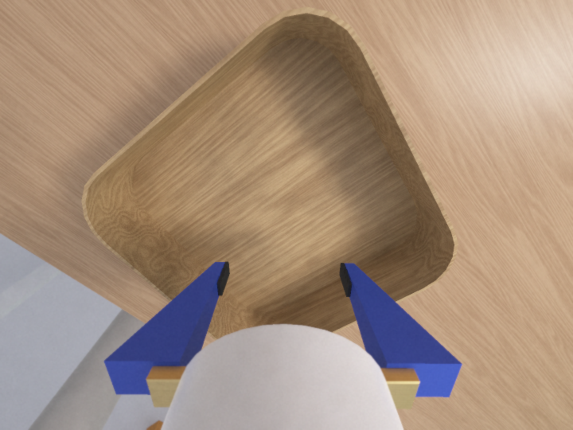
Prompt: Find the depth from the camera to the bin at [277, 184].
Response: 8.2 inches

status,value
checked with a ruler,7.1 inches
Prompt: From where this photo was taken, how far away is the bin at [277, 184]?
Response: 7.1 inches

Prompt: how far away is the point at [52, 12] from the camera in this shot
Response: 5.6 inches

